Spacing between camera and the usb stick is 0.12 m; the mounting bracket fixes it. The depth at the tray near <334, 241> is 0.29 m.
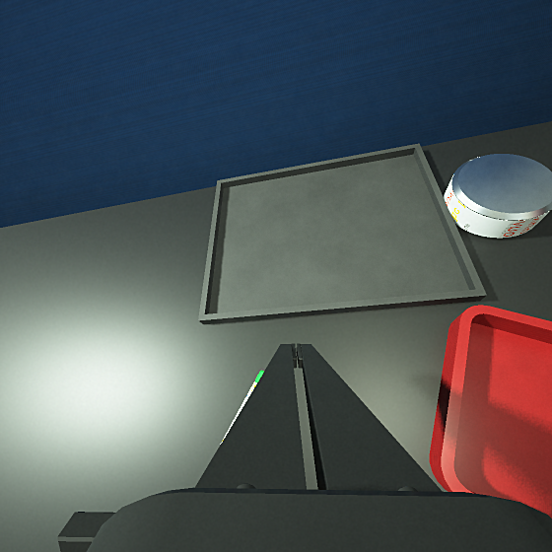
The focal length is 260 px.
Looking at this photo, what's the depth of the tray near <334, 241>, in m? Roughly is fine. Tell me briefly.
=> The stated value is 0.29 m.
